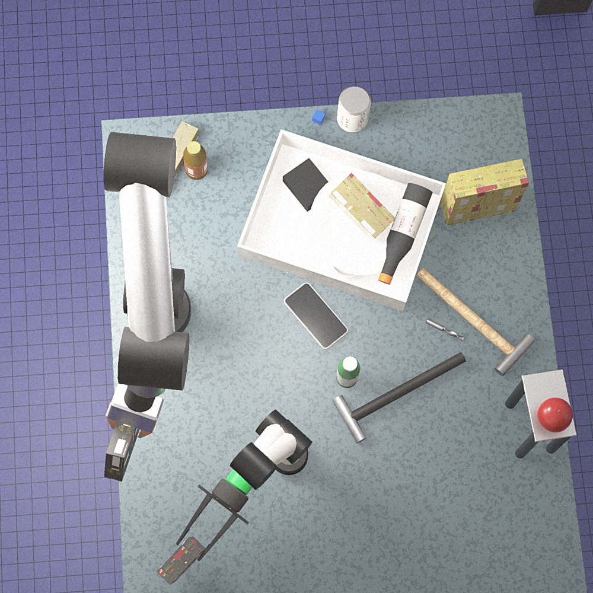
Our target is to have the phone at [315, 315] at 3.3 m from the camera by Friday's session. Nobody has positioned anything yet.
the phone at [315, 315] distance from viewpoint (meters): 3.34
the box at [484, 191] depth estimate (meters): 3.24
